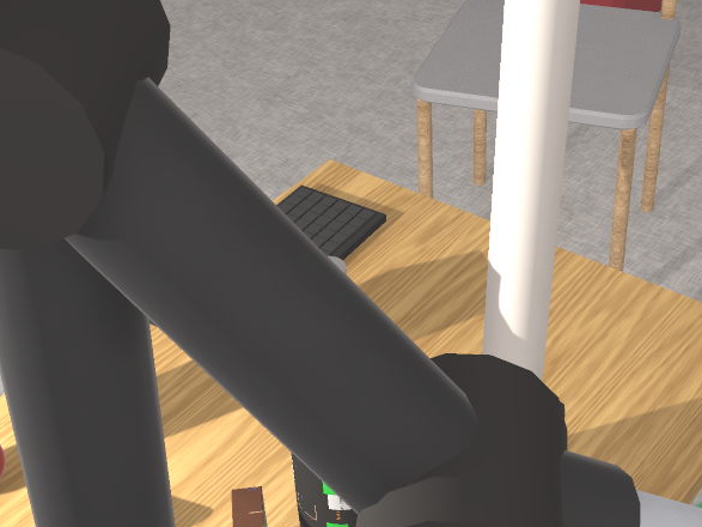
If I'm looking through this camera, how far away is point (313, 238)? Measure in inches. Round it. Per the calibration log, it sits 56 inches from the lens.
The answer is 56 inches.
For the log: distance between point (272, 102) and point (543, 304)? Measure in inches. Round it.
It comes to 85 inches.
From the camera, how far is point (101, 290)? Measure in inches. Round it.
Depth: 20 inches.
